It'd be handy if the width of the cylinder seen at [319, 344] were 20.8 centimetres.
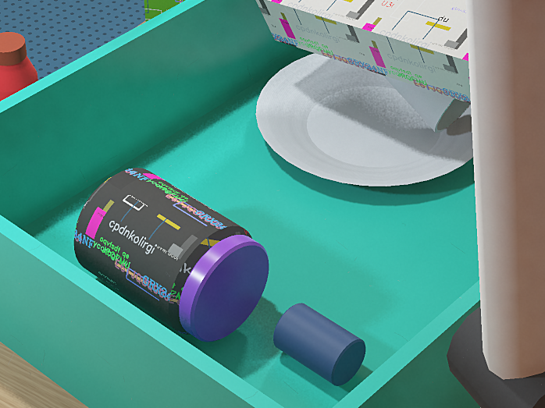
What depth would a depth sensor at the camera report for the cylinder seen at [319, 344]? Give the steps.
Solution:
Real size ≈ 3.7 cm
Edges: (305, 366), (333, 321)
Size in pixels = √((333 − 305)² + (366 − 321)²) = 53 px
Focal length ≈ 1430 px
Depth = focal length × real size / size in pixels = 1430 × 3.7 / 53 = 99.8 cm
